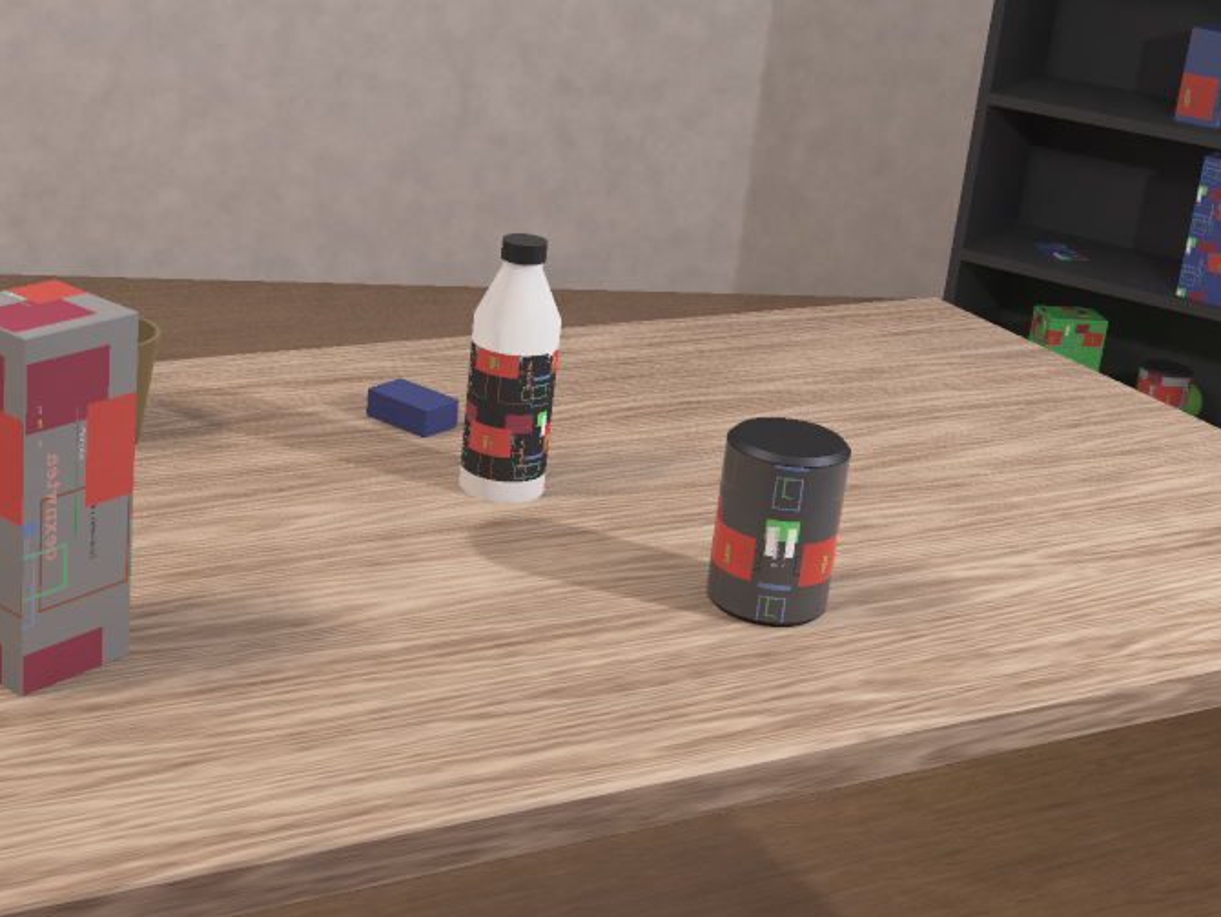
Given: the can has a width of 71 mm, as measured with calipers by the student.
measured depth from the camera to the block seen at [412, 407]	1487 mm
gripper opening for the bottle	56 mm
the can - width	71 mm
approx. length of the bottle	183 mm
